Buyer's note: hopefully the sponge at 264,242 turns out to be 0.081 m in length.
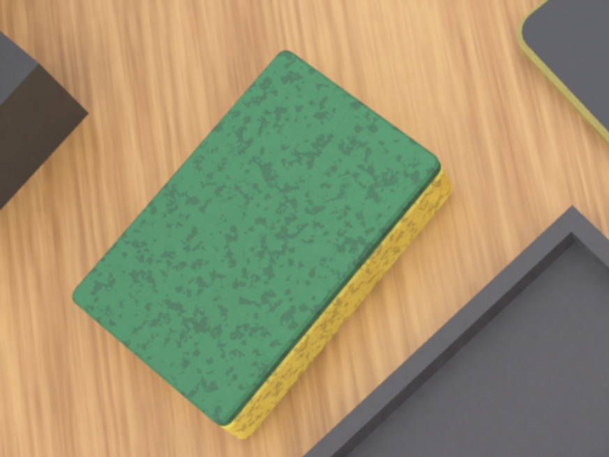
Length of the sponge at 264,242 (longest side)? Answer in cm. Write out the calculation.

Distance from the camera ≈ 51.6 cm
Edge pixels: (155, 371), (372, 110)
Size in pixels = √((372 − 155)² + (371 − 110)²) = 339 px
Focal length ≈ 1560 px
Real size = distance from the camera × size in pixels / focal length = 51.6 × 339 / 1560 = 11.2 cm
